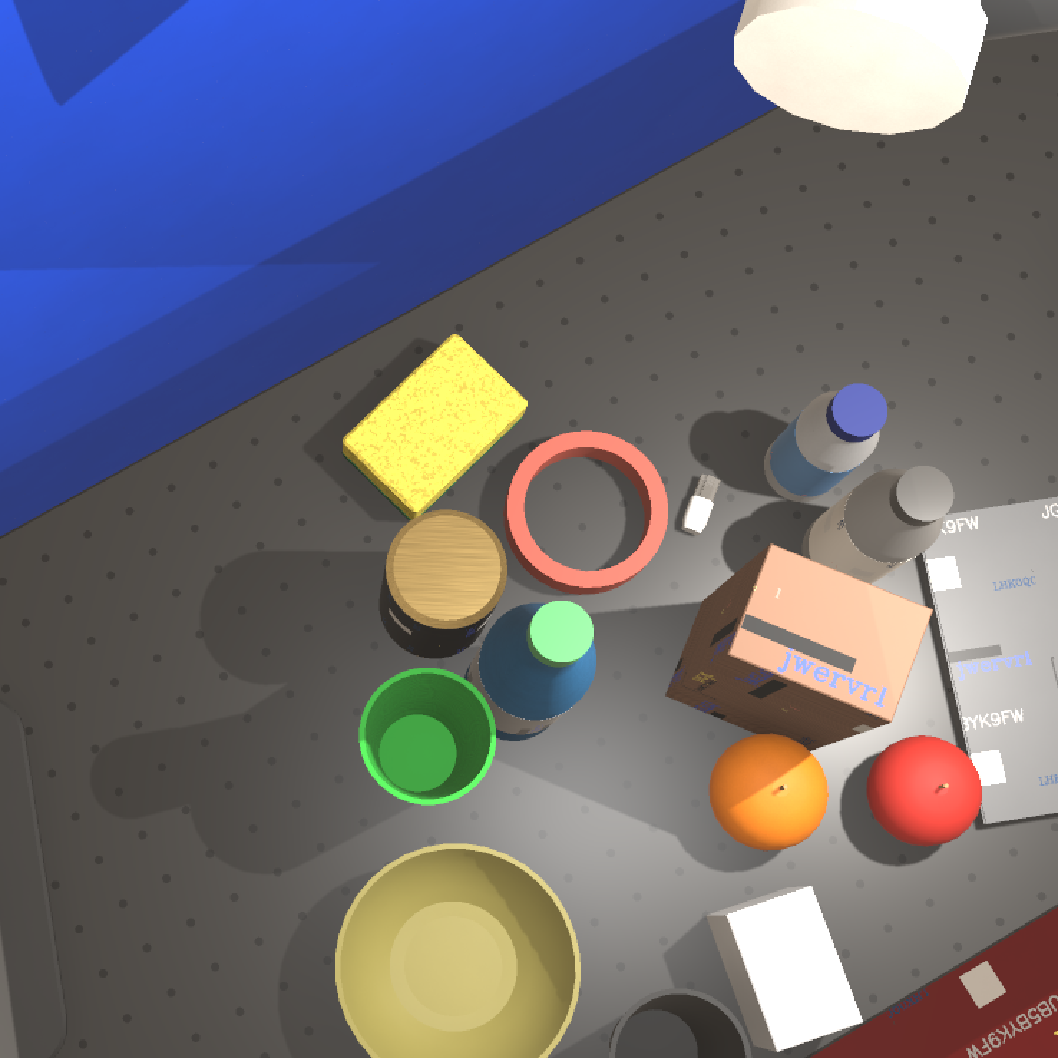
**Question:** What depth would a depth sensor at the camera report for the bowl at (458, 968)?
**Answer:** Around 1075 millimeters.

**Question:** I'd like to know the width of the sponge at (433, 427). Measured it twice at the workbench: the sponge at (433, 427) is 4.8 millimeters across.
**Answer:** I think there's been a mix-up: it looks like 66 millimeters, not 4.8 millimeters.

